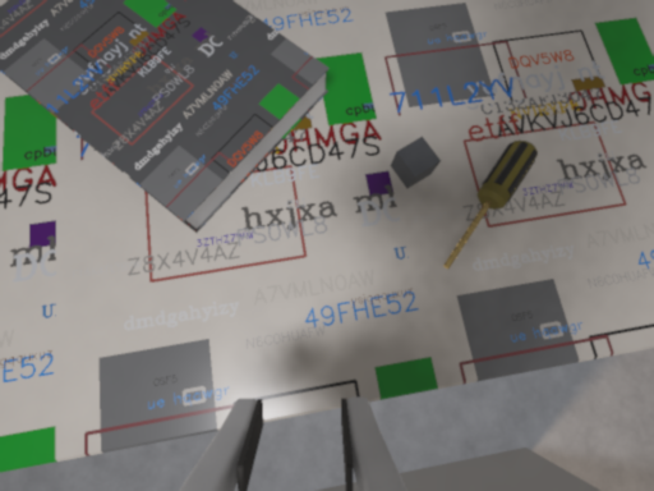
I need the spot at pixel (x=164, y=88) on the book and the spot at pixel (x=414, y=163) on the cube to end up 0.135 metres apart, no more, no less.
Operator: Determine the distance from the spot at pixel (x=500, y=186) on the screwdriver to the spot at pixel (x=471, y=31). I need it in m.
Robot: 0.153 metres.
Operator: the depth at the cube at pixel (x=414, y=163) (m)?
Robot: 0.246 metres.
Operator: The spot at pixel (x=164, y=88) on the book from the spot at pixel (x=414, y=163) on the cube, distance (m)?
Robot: 0.185 metres.
